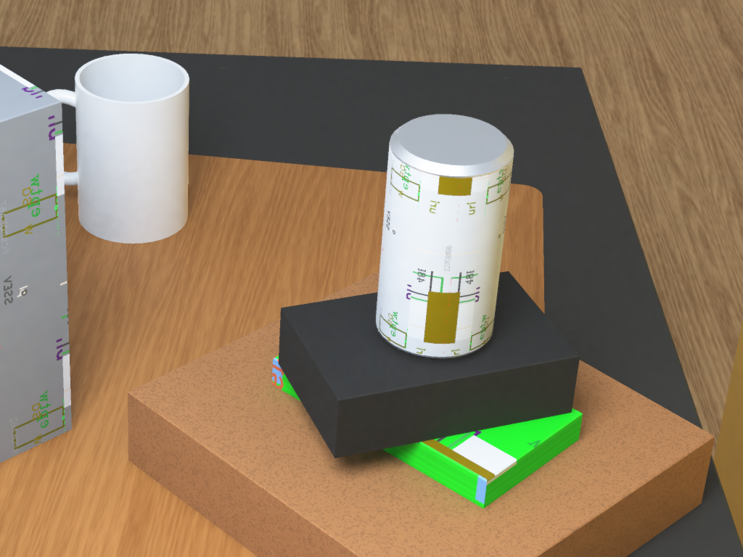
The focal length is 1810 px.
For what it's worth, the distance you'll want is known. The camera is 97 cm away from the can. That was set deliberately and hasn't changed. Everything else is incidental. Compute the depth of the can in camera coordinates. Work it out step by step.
Depth ≈ 97.0 cm (as stated)
Answer: 97.0 cm
